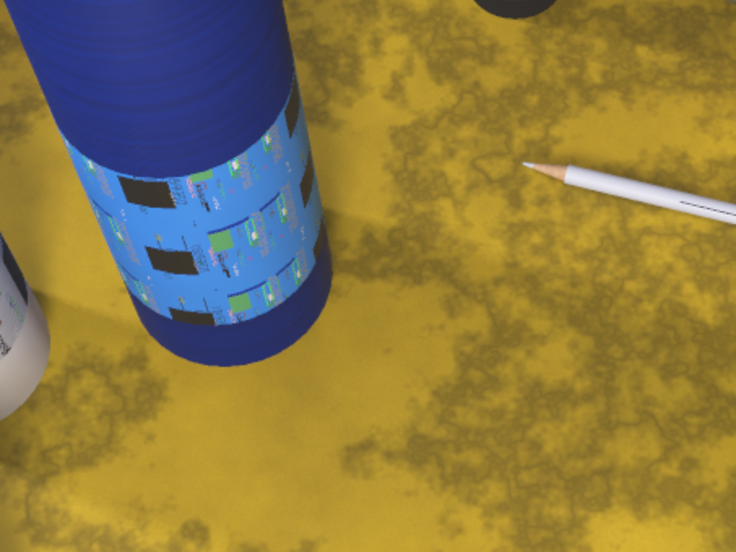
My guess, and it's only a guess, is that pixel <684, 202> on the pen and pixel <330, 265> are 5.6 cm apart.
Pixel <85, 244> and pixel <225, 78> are 22.7 cm apart.
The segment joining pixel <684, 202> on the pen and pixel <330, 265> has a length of 15.7 cm.
